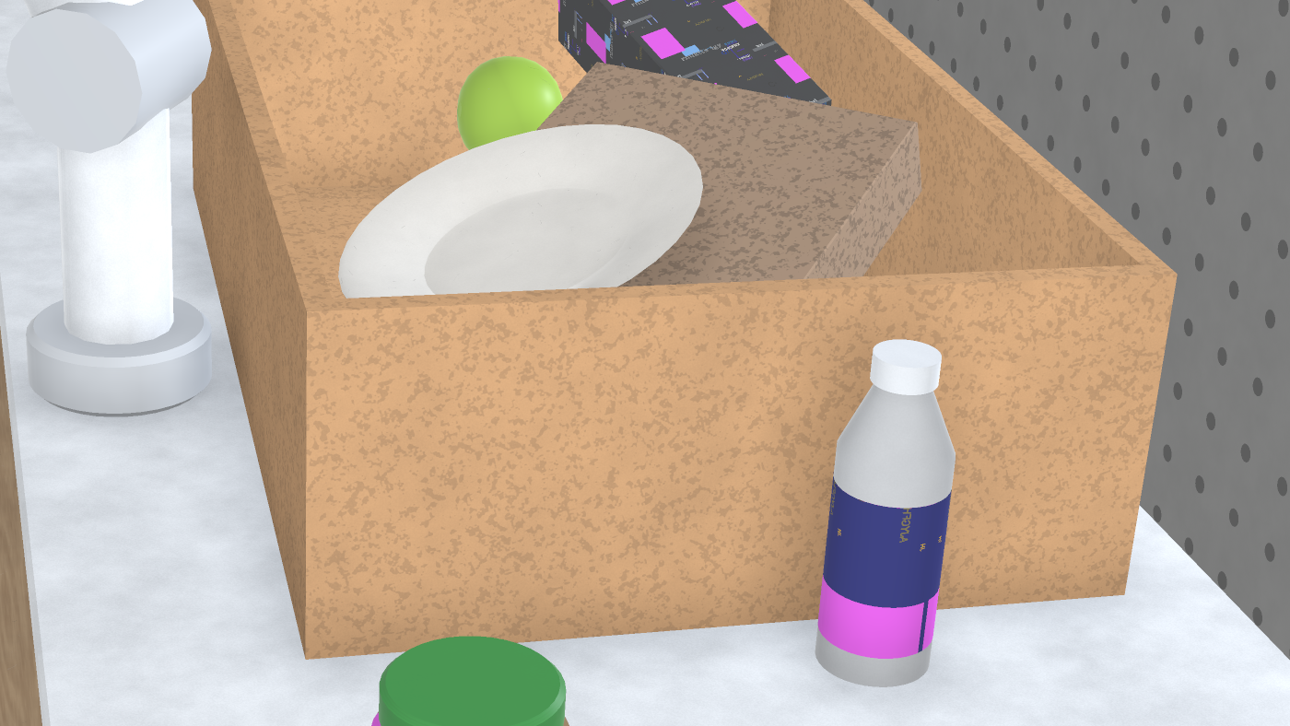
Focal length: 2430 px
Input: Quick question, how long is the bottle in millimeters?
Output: The longest visible dimension of the bottle is 160 mm.
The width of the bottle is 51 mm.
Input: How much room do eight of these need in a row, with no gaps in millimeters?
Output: Going by the figure you gave, it's 408 mm.
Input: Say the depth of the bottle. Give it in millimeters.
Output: Seen from the camera, the bottle lies at a depth of 1043 mm.
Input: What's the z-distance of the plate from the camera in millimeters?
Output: The depth of the plate is 1202 mm.
